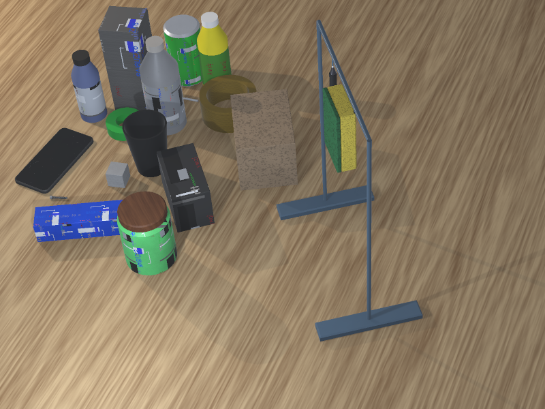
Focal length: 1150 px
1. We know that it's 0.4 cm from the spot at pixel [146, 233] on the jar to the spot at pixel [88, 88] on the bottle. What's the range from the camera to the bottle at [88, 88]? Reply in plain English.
Estimated at 2 metres.
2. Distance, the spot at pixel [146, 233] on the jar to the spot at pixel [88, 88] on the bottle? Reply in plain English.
It looks closer to 0.4 metres, so I'd double-check that 0.4 cm.
